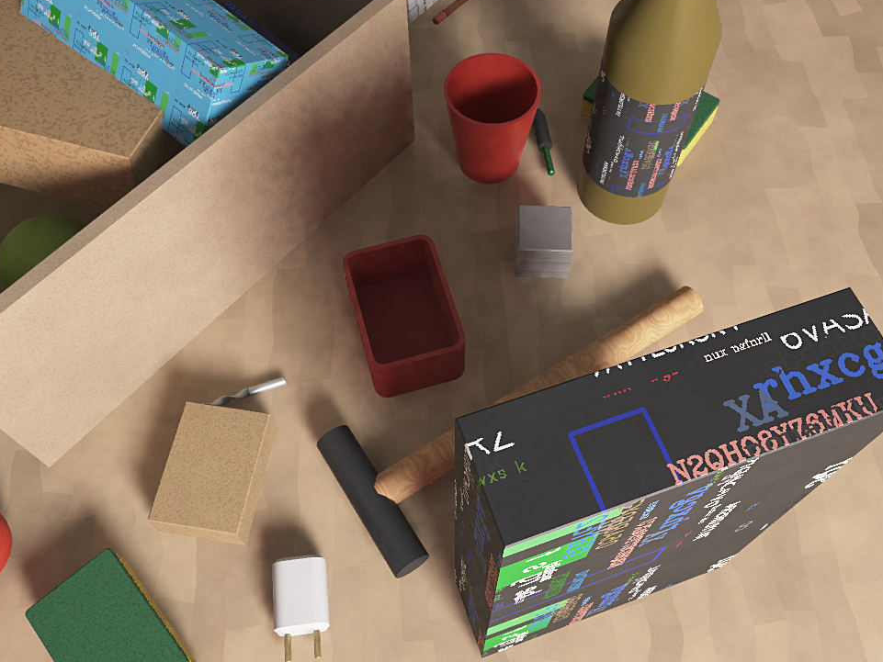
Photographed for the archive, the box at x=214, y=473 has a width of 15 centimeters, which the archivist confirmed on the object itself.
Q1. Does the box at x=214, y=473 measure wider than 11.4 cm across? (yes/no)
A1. Yes

